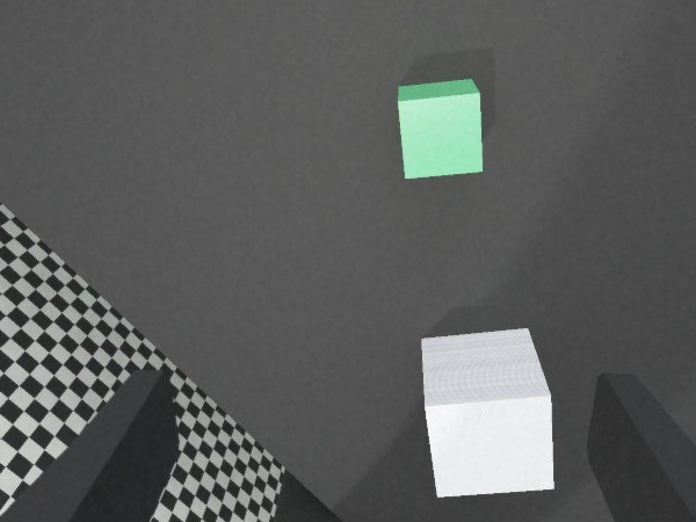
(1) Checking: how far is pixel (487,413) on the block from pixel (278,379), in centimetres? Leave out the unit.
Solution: 10.1
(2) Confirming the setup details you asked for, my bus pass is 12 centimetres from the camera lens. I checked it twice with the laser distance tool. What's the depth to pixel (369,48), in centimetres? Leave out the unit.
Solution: 21.9
